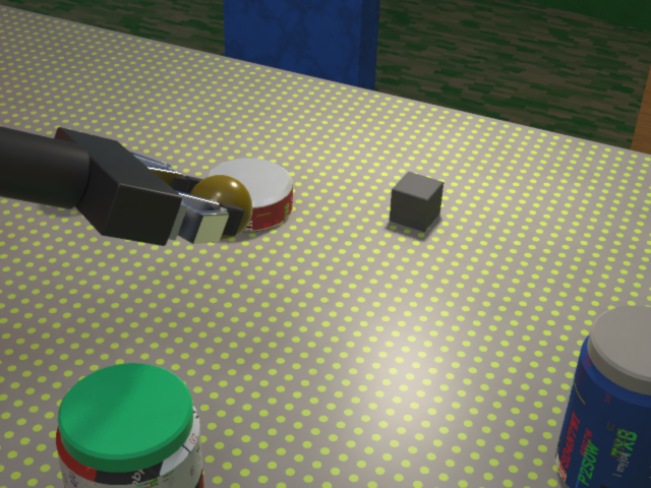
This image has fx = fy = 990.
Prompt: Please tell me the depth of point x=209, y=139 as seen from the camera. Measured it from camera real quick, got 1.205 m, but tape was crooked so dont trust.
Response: 1.067 m

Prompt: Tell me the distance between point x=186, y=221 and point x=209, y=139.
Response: 0.447 m

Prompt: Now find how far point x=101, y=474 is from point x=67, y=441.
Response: 0.027 m

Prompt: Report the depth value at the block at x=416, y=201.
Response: 0.923 m

